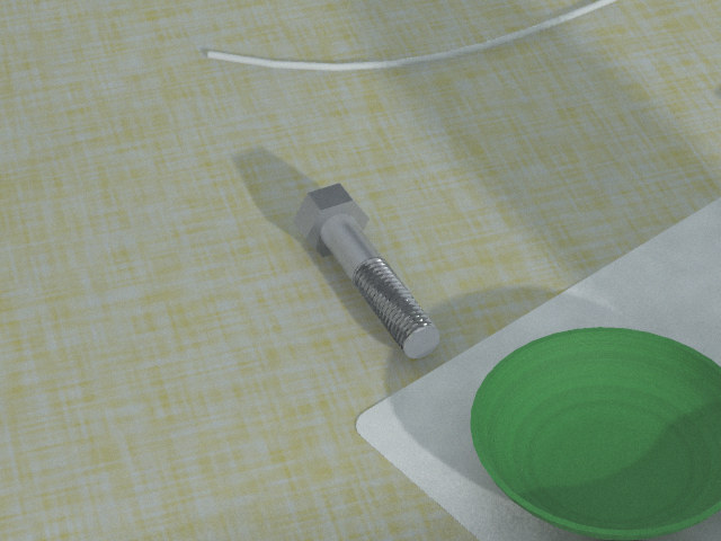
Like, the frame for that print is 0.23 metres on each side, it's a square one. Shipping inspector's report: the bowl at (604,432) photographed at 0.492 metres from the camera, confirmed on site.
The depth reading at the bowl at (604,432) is 0.492 metres.
